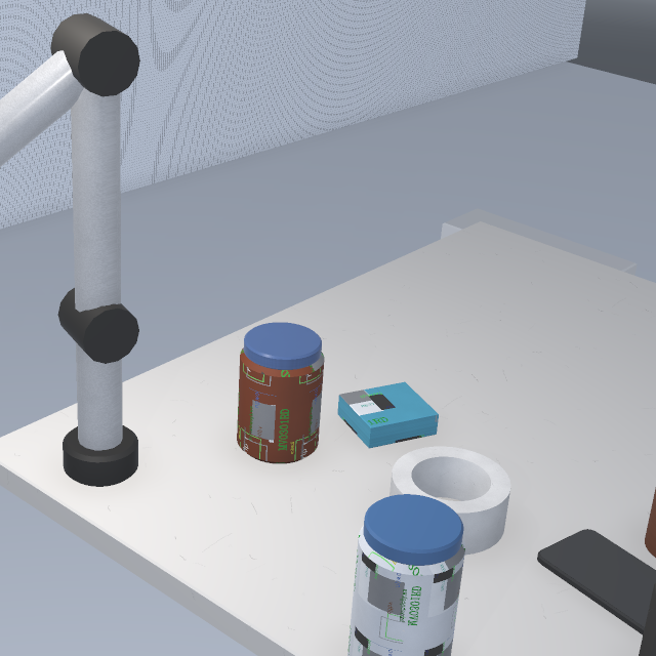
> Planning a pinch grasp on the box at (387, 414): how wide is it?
0.3 feet
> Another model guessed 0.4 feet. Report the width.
0.3 feet
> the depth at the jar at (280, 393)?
4.3 feet
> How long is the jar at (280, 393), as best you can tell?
0.5 feet
